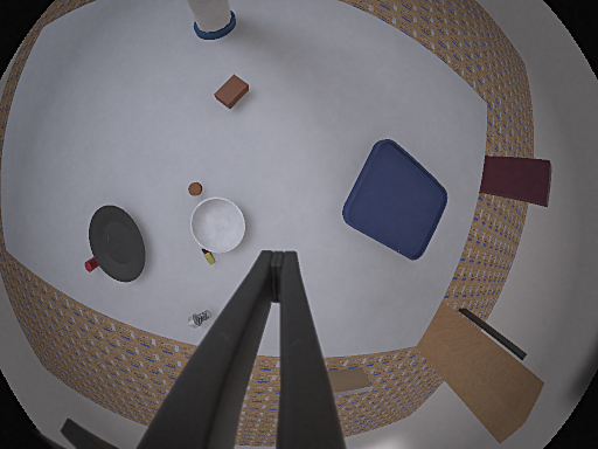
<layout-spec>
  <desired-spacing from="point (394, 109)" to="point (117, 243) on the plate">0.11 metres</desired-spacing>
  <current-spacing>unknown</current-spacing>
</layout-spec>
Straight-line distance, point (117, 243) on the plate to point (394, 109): 0.69 metres.
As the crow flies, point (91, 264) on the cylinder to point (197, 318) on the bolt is 0.3 metres.
